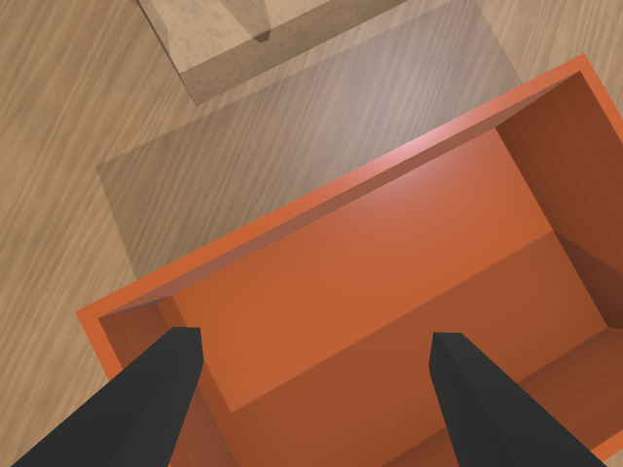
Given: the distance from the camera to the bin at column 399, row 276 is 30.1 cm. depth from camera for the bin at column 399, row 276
30.1 cm
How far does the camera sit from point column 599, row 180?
About 25.2 cm
